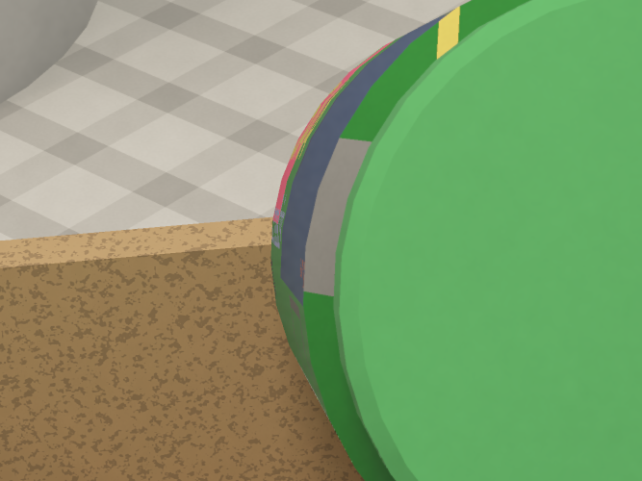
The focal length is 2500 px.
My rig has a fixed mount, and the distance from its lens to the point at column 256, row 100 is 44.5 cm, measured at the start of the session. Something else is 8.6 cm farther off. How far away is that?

53.1 cm

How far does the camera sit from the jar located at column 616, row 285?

~20 cm

